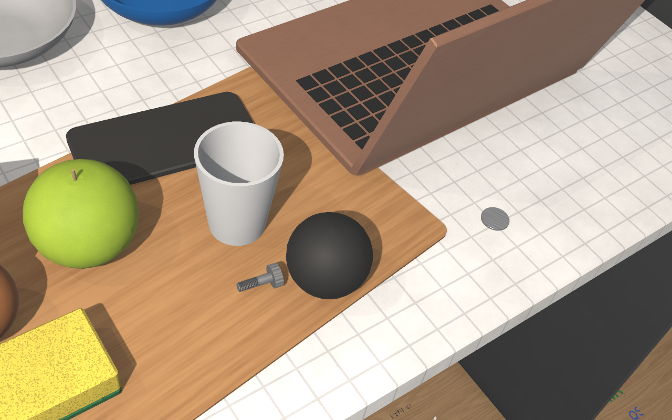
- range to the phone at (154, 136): 0.7 m
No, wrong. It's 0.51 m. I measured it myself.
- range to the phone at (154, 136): 0.51 m
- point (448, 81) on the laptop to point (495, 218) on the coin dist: 0.11 m
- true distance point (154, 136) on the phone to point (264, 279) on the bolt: 0.13 m
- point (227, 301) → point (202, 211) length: 0.07 m
